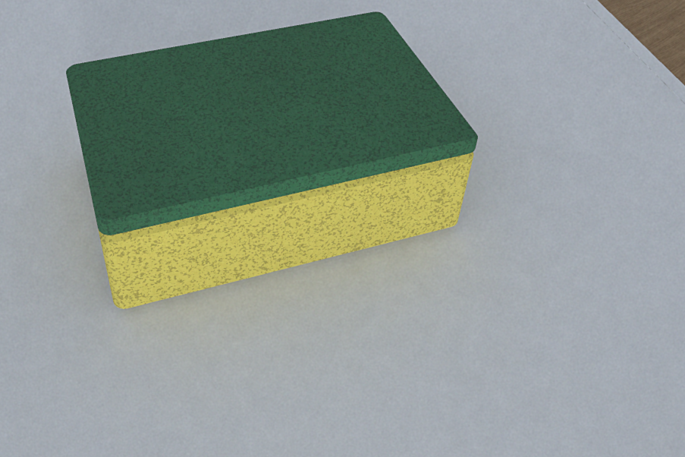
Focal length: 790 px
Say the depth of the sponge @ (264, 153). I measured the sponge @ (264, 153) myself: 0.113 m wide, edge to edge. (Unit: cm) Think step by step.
Real span = 11.3 cm (as stated)
Endpoints: (89, 188), (459, 112)
Apparent span = √((459 - 89)² + (188 - 112)²) = 378 px
Distance from the camera = focal length × real span / apparent span = 790 × 11.3 / 378 = 23.6 cm
